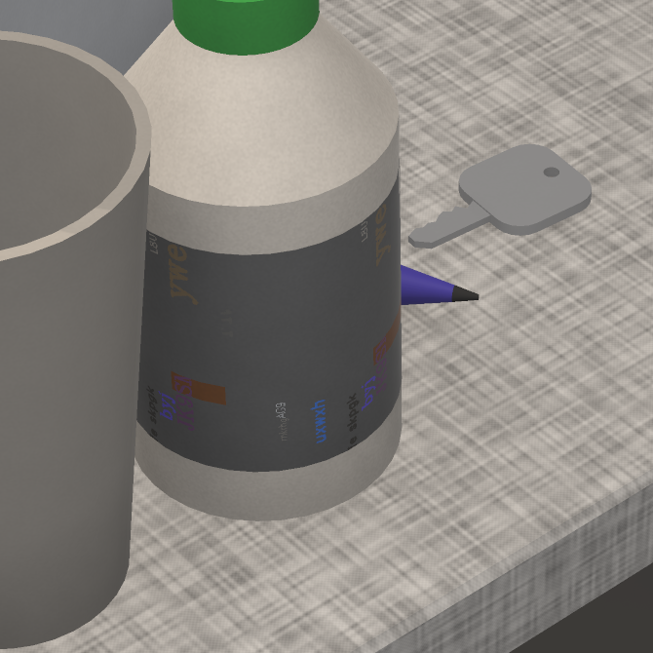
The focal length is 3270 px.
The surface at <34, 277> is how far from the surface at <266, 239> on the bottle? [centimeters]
6.8 cm
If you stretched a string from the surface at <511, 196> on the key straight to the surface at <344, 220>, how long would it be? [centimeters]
13.4 cm
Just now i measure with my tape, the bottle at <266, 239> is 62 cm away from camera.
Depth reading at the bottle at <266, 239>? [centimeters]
62 cm
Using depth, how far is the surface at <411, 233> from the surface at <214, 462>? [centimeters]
9.8 cm
